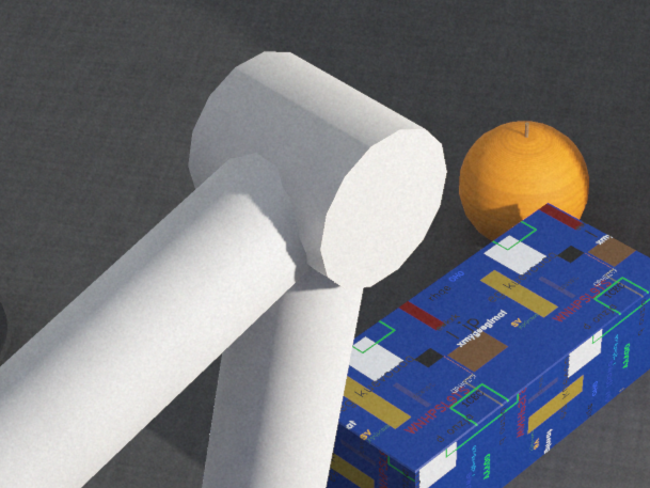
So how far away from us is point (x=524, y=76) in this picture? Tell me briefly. The scene depth at point (x=524, y=76) is 1535 mm.
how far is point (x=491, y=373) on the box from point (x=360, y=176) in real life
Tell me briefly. Point (x=491, y=373) on the box and point (x=360, y=176) are 444 mm apart.
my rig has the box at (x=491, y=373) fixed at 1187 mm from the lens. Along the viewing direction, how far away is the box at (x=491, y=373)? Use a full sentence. The box at (x=491, y=373) has a depth from the camera of 1187 mm.
